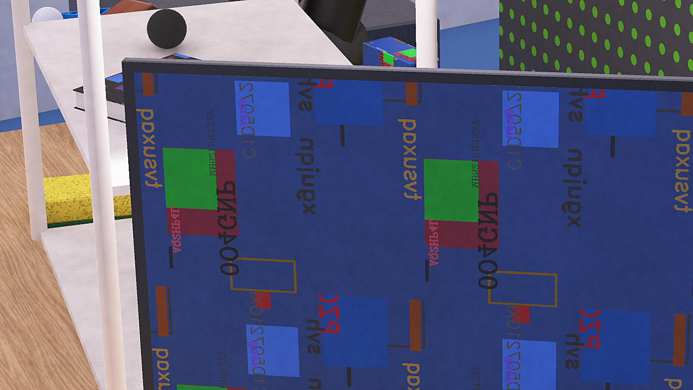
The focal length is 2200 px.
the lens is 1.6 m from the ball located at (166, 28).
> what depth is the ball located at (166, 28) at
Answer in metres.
1.6 m
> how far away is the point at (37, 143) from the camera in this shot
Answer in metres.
approximately 1.72 m
